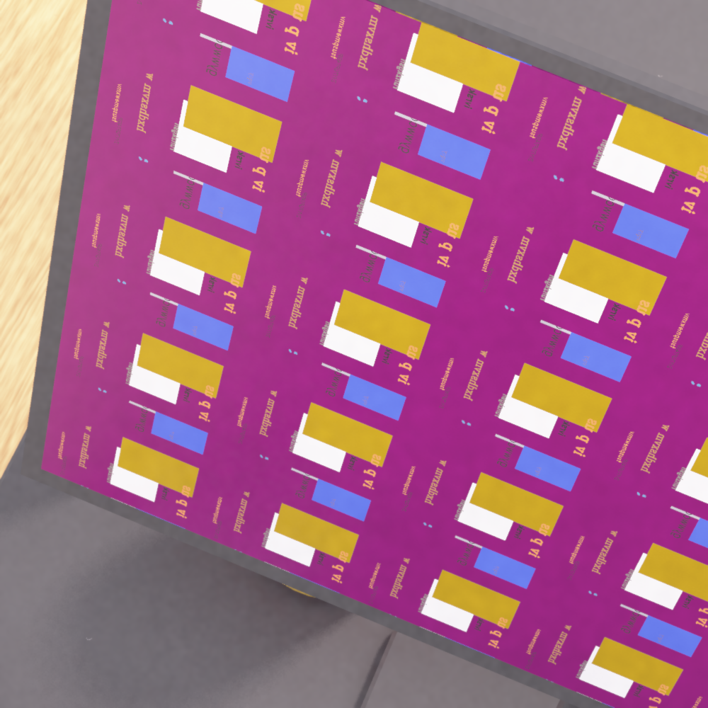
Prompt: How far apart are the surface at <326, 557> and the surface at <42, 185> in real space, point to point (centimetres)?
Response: 146.8

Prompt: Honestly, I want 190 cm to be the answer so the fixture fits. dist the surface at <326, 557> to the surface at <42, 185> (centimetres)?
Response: 146.8

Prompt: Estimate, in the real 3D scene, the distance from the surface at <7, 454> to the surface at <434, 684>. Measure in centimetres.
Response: 115

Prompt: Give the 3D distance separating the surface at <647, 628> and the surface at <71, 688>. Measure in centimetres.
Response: 29

